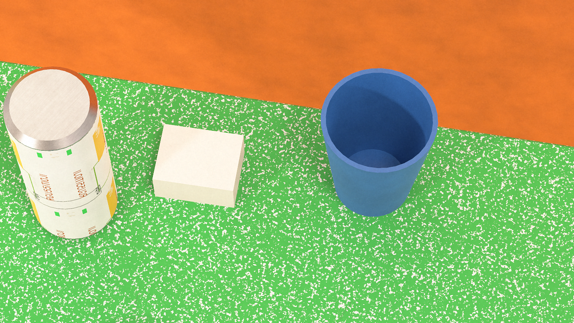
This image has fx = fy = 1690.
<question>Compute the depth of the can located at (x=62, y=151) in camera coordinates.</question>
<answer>approx. 94.1 cm</answer>
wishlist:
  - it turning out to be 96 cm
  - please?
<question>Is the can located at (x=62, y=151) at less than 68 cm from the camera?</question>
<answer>no</answer>
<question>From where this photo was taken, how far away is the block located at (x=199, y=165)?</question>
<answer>approx. 104.9 cm</answer>
